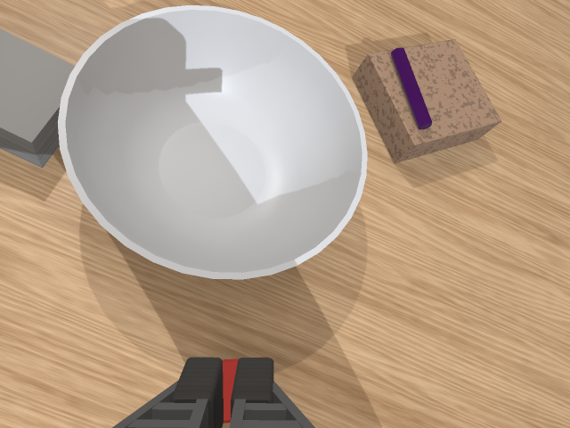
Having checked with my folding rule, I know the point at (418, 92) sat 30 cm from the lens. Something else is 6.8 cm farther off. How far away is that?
It works out to 36.8 cm.

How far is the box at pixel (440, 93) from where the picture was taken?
The box at pixel (440, 93) has a depth from the camera of 31.8 cm.

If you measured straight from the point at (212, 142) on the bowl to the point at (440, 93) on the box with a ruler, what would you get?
A straight line from the point at (212, 142) on the bowl to the point at (440, 93) on the box would be 16 cm long.

